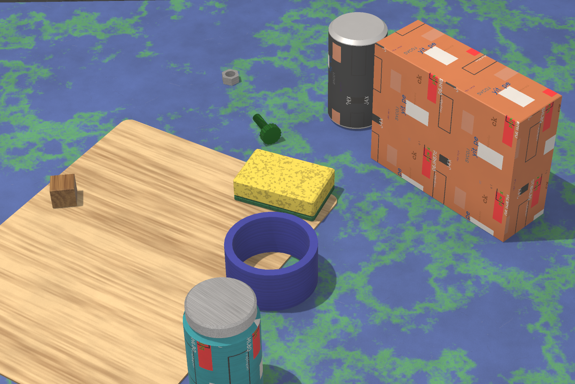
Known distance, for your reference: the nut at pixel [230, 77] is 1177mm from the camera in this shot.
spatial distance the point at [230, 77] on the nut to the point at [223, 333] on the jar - 424mm
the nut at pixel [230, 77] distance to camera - 1177mm
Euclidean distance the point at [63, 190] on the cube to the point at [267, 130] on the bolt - 195mm
